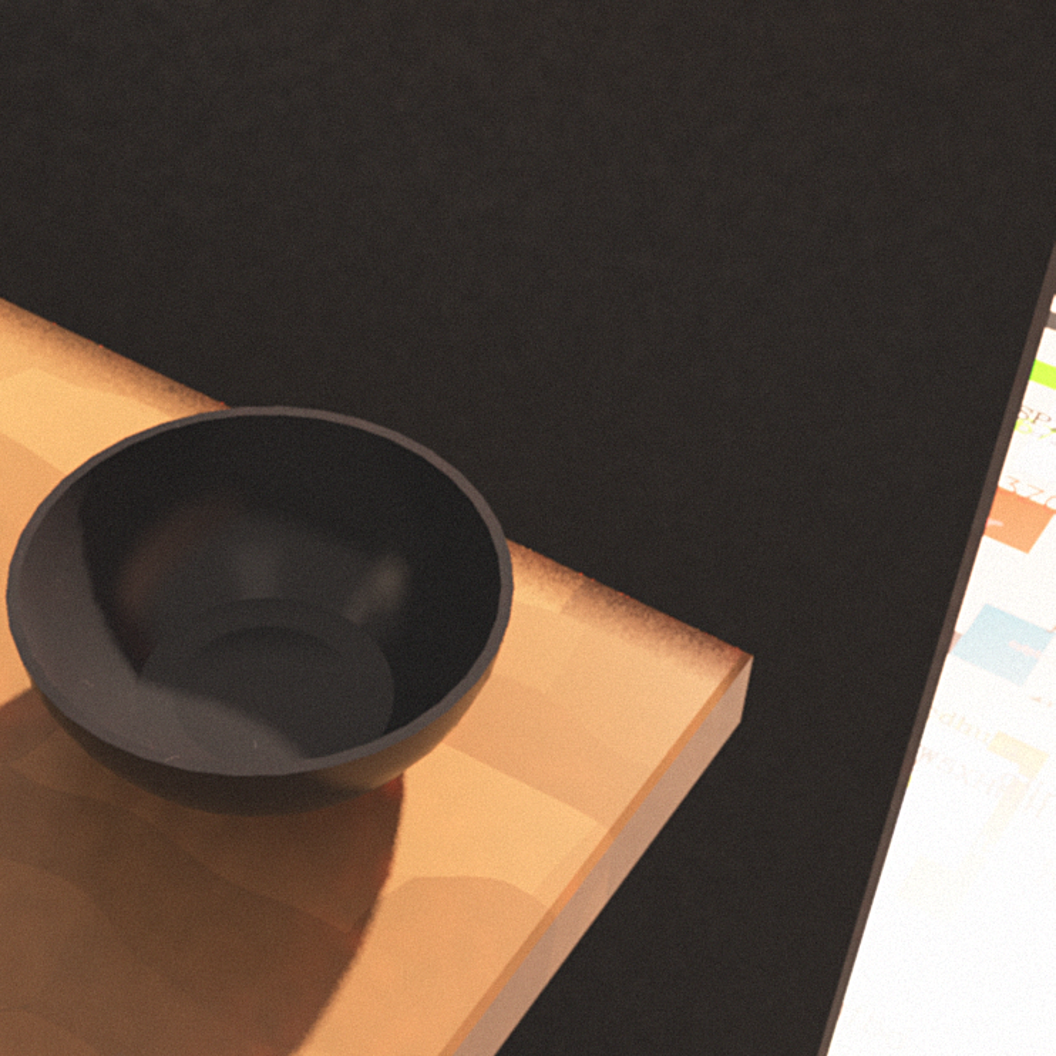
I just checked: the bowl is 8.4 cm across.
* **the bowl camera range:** 39.8 cm
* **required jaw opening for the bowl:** 8.4 cm
